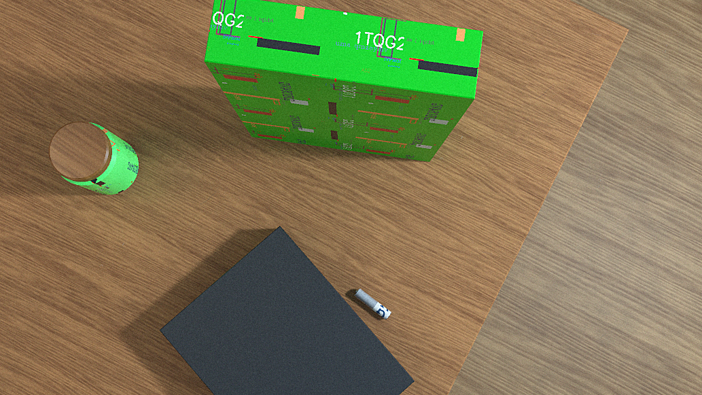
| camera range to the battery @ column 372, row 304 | 33 inches |
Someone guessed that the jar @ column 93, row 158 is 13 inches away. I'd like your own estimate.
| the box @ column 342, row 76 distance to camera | 22 inches |
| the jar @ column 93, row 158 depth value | 30 inches |
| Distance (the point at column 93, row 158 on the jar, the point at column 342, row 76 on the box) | 12 inches |
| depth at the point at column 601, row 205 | 63 inches |
